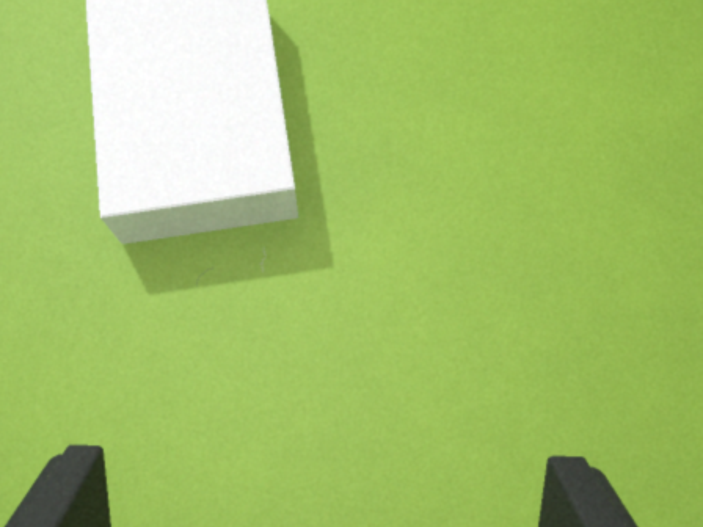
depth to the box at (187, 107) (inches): 10.5
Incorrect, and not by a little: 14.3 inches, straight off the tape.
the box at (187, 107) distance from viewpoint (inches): 14.3
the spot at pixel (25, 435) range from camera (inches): 13.6
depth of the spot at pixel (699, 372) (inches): 14.3
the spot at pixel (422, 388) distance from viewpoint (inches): 14.1
